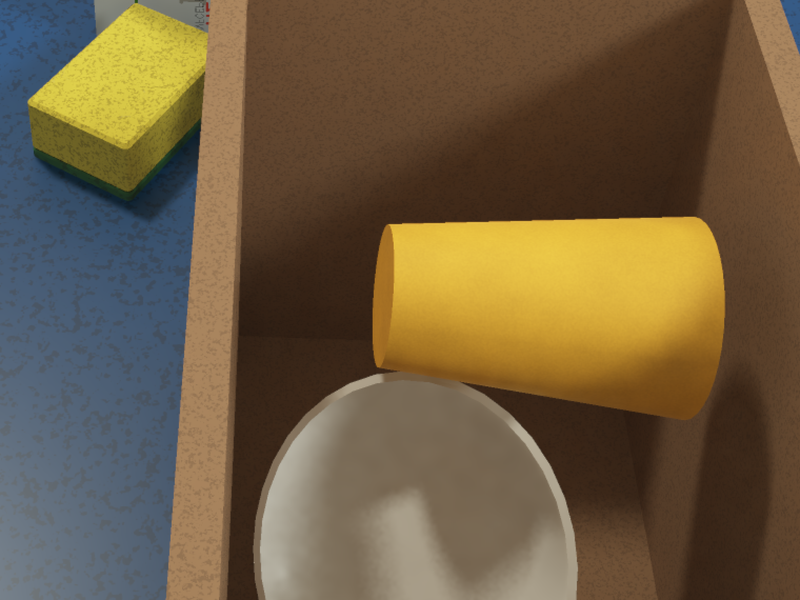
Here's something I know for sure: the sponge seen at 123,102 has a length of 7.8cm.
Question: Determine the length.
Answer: 7.8cm.

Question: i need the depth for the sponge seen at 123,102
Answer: 54.4cm.

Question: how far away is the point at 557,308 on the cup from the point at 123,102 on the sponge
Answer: 24.9cm.

